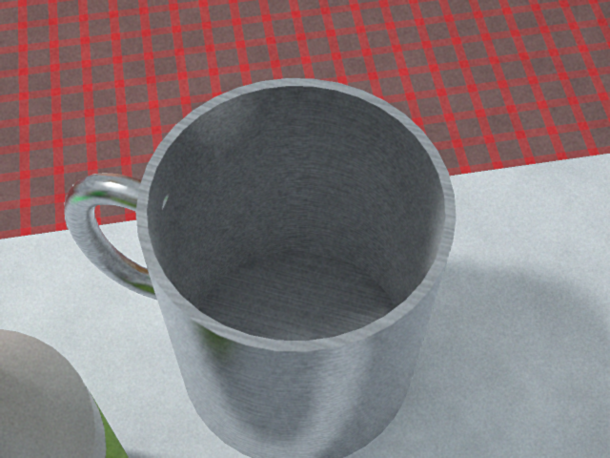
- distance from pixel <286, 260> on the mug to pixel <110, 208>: 1068mm
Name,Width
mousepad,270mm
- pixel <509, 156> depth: 1442mm
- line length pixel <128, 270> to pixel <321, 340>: 118mm
